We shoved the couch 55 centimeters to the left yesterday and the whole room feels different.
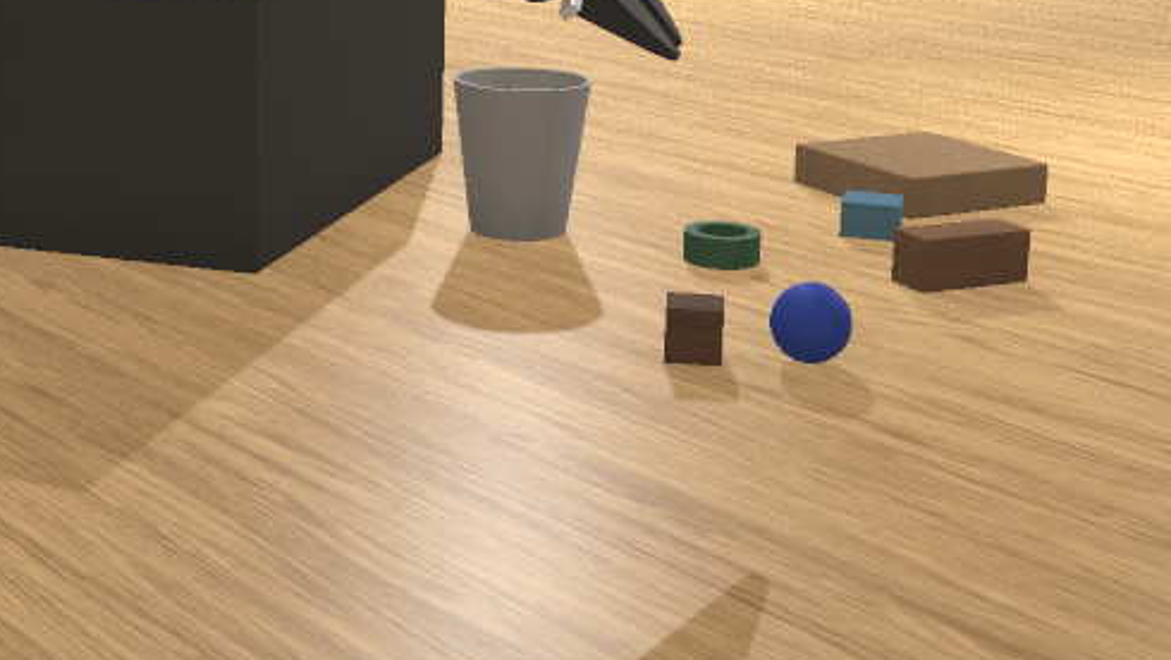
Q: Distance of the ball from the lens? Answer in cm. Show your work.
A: Real size ~ 4.1 cm
Opposite edges: (770, 322), (851, 322)
Apparent size = 851 - 770 = 81 px
Focal length ~ 1850 px
Depth = focal length * real size / apparent size = 1850 * 4.1 / 81 = 93.6 cm
